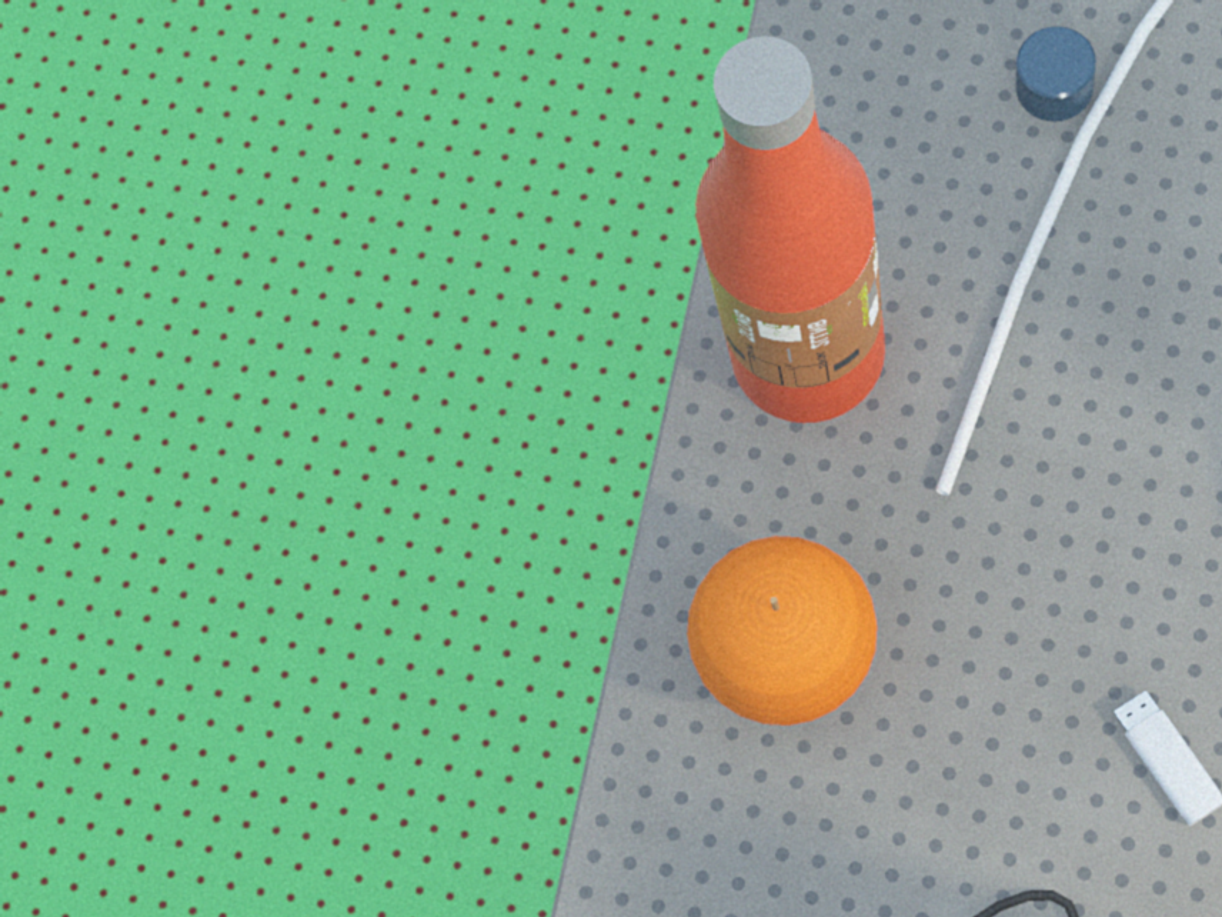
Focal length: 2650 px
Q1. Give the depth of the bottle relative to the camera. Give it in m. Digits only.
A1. 0.871

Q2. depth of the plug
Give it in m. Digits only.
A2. 0.964

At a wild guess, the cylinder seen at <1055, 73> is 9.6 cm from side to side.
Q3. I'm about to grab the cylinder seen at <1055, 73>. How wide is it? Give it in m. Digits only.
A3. 0.03

